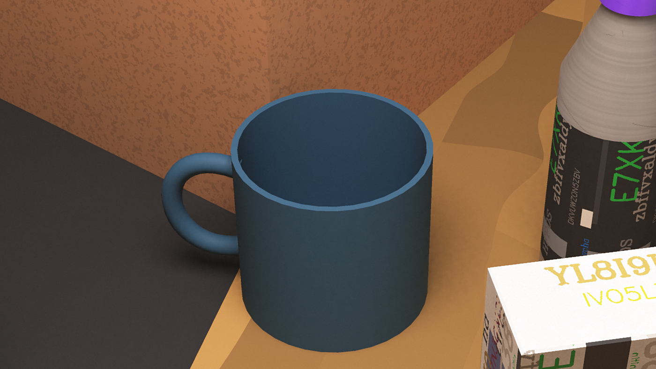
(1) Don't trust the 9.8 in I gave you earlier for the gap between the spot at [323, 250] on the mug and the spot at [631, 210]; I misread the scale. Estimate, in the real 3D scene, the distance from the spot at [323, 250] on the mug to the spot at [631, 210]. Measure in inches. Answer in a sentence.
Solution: I'd say 5.5 in.
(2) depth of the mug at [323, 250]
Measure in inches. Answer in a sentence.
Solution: I'd say 22.6 in.
